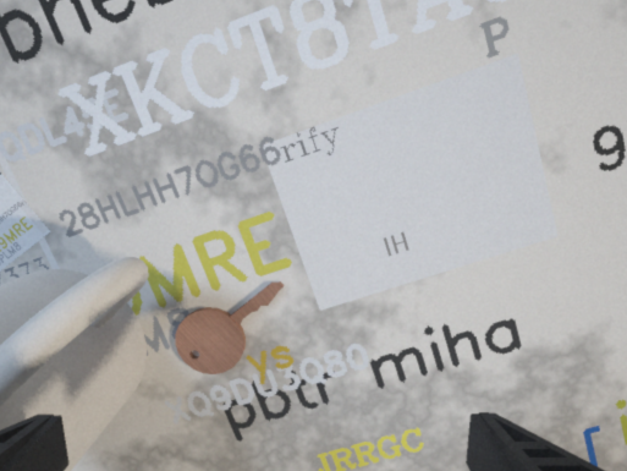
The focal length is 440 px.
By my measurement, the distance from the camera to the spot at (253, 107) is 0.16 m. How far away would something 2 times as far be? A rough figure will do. 0.32 m
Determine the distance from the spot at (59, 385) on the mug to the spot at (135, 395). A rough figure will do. about 0.06 m
